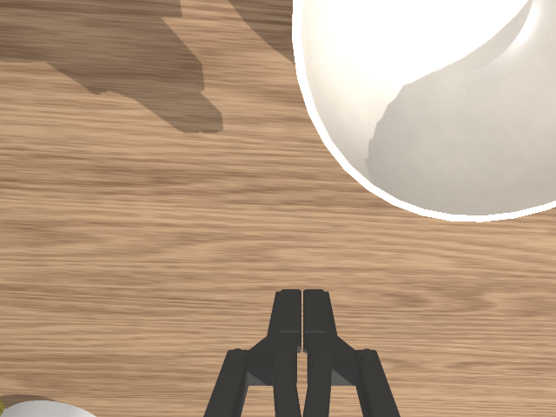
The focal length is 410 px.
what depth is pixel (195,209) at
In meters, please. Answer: 0.238
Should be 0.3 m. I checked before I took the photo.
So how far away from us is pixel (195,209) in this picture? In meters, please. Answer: 0.3
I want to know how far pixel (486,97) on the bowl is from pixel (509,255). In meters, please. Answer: 0.14
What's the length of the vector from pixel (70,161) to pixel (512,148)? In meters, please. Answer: 0.276
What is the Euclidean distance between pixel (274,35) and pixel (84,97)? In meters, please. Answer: 0.123
